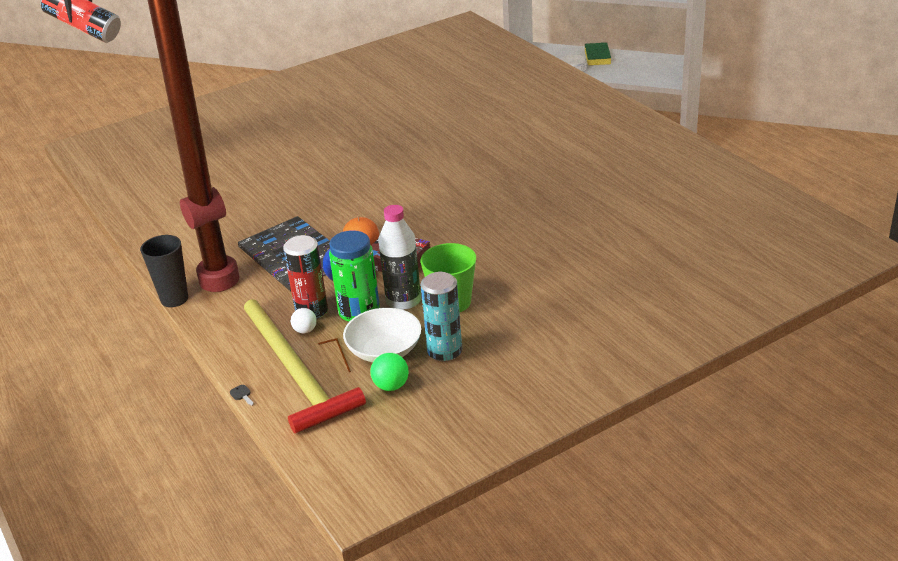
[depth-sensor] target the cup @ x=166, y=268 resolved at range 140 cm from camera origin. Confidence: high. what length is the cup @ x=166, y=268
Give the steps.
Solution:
Distance from the camera = 140.0 cm (given)
Endpoints: (159, 236), (169, 306)
Apparent span = sqrt((169 - 159)^2 + (306 - 236)^2) = 71 px
Focal length: about 1130 px
Real span = distance from the camera * apparent span / focal length = 140.0 * 71 / 1130 = 8.8 cm
